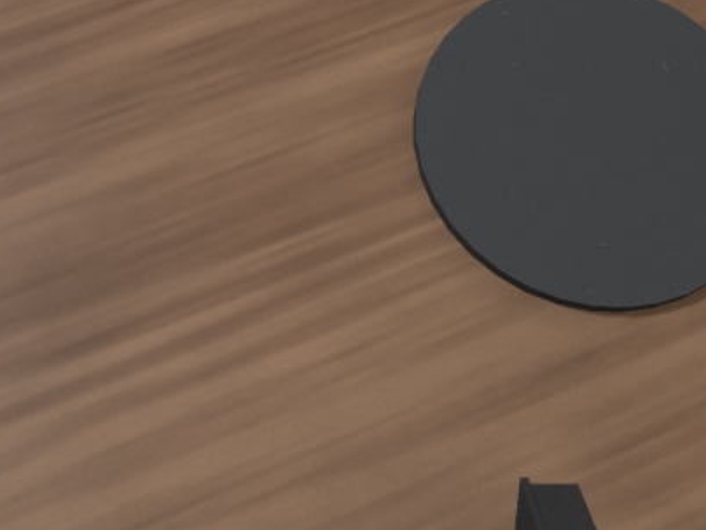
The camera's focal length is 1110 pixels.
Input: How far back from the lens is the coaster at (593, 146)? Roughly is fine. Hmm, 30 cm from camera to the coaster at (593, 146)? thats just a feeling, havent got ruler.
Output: about 28 cm
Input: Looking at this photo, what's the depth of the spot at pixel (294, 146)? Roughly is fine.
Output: about 28 cm
